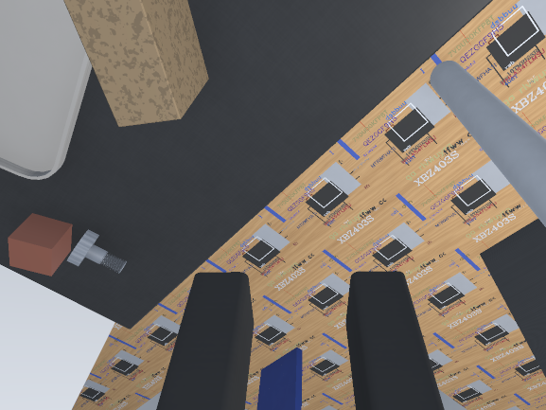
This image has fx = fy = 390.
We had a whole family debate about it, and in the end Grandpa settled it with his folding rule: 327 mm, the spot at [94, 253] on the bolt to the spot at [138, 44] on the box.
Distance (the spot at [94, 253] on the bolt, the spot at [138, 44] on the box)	327 mm.
